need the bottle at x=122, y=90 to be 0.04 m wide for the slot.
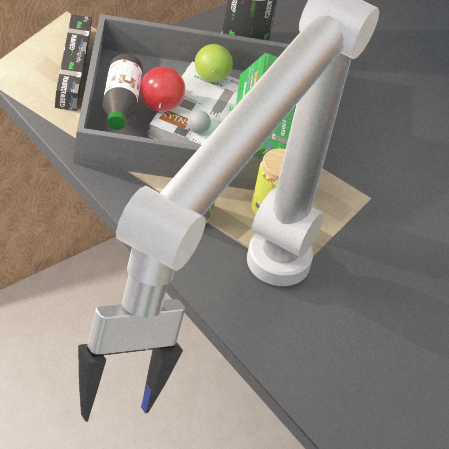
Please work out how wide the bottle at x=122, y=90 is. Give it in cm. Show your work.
Distance ≈ 295.3 cm
Endpoints: (105, 89), (138, 95)
Apparent size = sqrt((138 - 105)^2 + (95 - 89)^2) = 34 px
Focal length ≈ 1750 px
True size = distance * apparent size / focal length = 295.3 * 34 / 1750 = 5.7 cm
